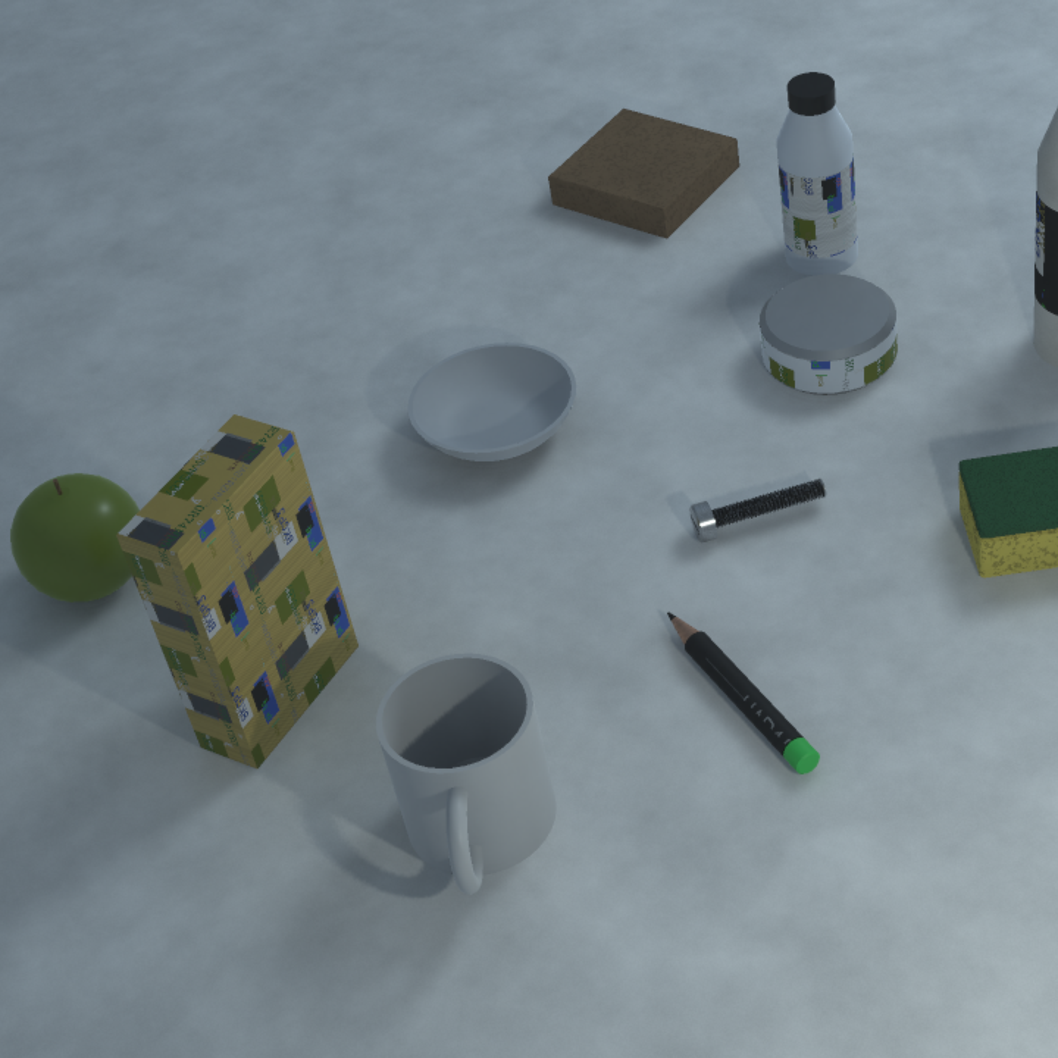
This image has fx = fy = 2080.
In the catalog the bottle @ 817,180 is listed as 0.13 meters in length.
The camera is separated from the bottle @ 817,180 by 1.27 meters.
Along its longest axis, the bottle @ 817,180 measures 0.13 meters.
